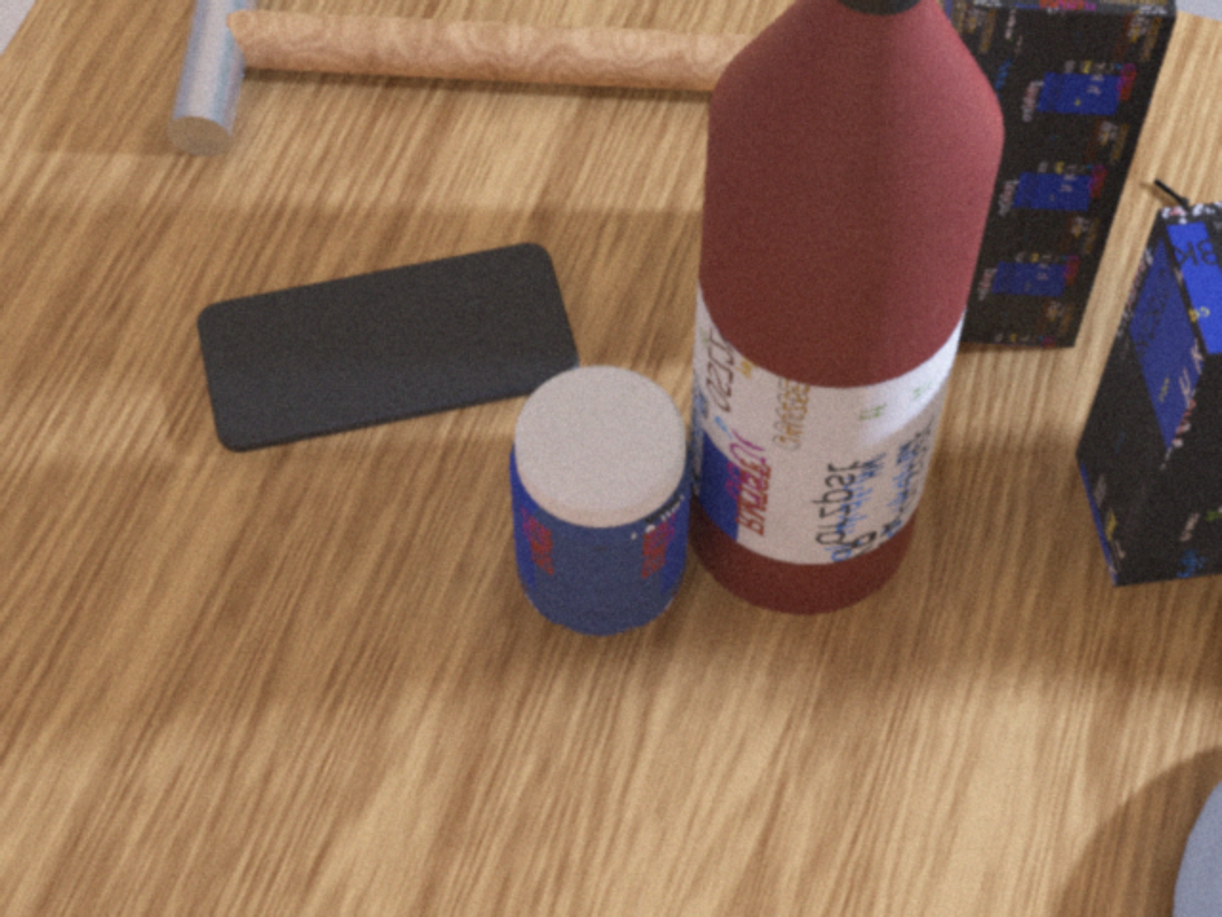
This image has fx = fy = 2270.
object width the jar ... 61 mm
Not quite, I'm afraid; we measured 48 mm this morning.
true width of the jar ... 48 mm
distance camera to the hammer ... 761 mm
